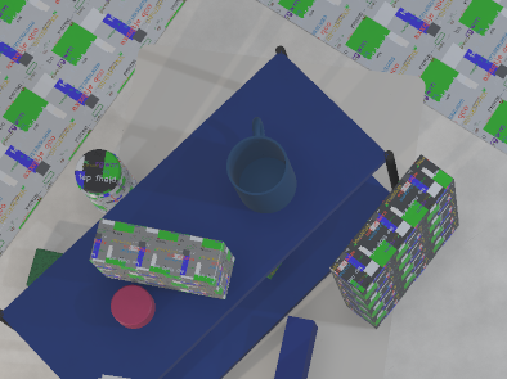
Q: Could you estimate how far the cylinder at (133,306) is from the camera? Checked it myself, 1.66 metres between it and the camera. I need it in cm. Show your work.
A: Depth ≈ 166.0 cm, as given
There's nothing to calculate: the depth is 166.0 cm.
